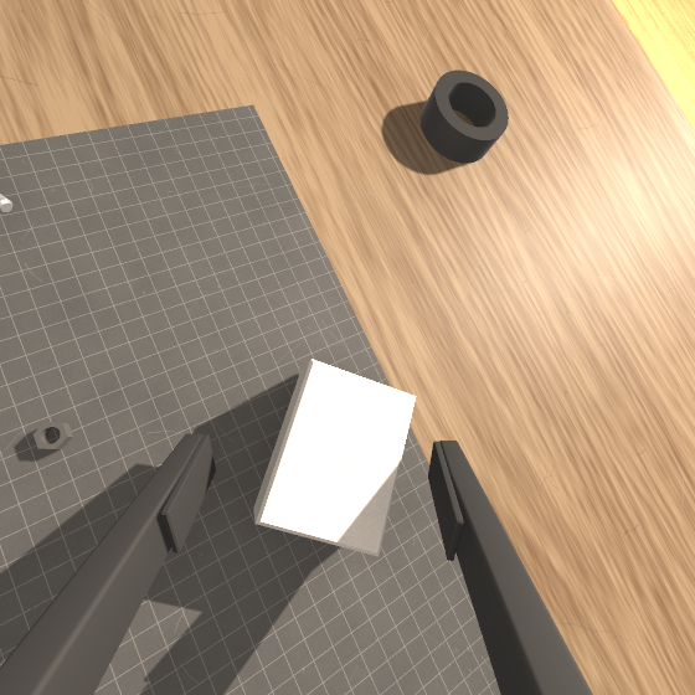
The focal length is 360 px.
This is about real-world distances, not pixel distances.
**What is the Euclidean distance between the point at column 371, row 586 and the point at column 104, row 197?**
The distance is about 21 centimetres.

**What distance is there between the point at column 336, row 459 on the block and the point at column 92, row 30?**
roughly 24.3 centimetres

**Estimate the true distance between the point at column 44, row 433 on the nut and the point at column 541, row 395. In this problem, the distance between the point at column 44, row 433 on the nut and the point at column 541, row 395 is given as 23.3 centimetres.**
I get 23.3 centimetres.

